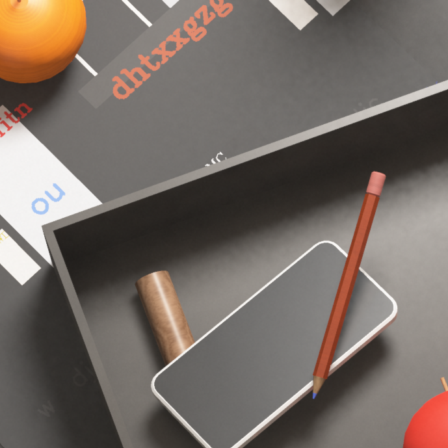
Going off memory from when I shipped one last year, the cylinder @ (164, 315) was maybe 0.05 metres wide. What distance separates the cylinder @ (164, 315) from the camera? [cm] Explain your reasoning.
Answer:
True size ~ 2.1 cm
Edge pixels: (149, 323), (182, 310)
Apparent size = sqrt((182 - 149)**2 + (323 - 310)**2) = 35 px
Focal length ~ 3260 px
Depth = focal length * true size / apparent size = 3260 * 2.1 / 35 = 195.6 cm
